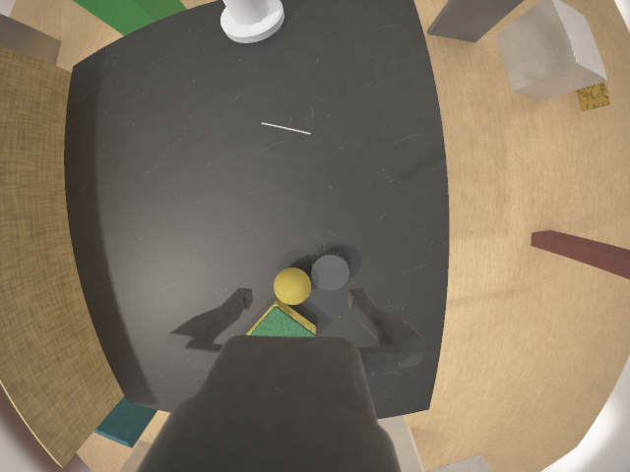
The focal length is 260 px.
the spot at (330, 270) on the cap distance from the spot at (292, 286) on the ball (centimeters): 5.1
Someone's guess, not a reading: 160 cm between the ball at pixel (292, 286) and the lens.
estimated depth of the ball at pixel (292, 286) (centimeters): 29.5
